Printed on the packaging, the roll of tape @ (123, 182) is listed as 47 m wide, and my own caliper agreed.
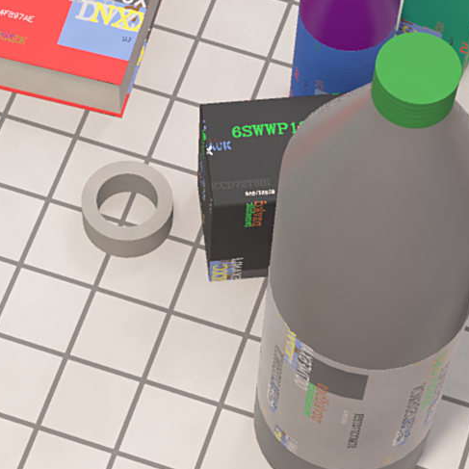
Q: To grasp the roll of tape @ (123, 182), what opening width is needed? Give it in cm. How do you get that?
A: 47 m can't be right, so I'll go by the picture.
Distance ≈ 94.2 cm
Edge pixels: (82, 209), (172, 209)
Size in the image = 172 − 82 = 90 px
Focal length ≈ 1820 px
Physical size = distance × size in the image ÷ focal length = 94.2 × 90 ÷ 1820 = 4.7 cm
